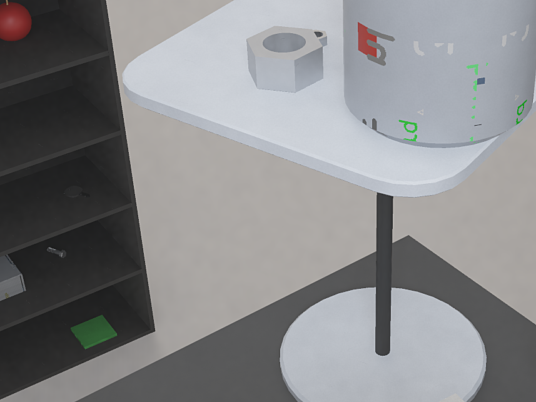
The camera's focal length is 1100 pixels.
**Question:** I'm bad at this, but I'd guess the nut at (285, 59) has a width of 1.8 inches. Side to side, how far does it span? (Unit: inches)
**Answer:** I'd say 1.4 inches.

